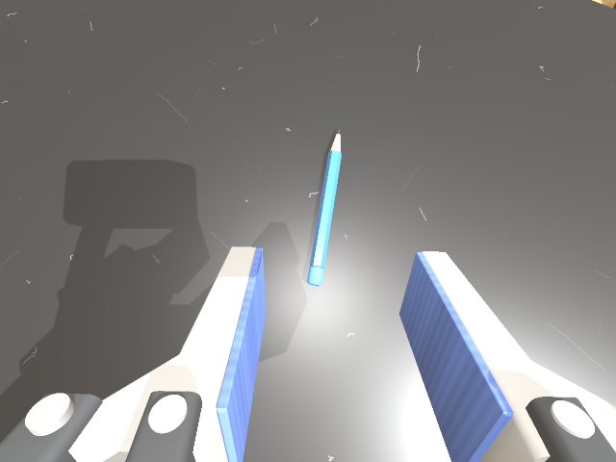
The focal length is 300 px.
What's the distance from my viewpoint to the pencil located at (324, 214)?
approx. 6.6in
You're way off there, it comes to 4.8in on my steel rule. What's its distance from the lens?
4.8in
